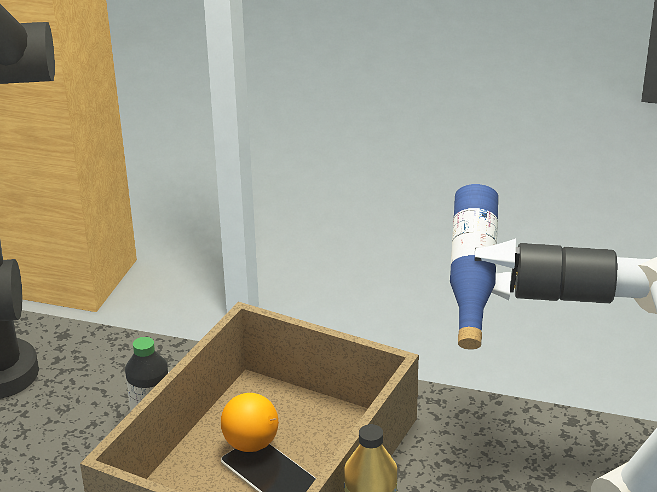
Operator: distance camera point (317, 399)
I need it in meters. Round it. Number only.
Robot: 1.9
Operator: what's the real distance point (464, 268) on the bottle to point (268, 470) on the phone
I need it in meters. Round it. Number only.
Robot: 0.4
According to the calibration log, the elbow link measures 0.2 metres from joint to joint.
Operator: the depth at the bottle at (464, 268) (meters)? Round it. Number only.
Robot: 1.6
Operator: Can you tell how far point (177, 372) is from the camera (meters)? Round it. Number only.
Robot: 1.8
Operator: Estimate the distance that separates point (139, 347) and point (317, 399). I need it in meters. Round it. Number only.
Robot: 0.3
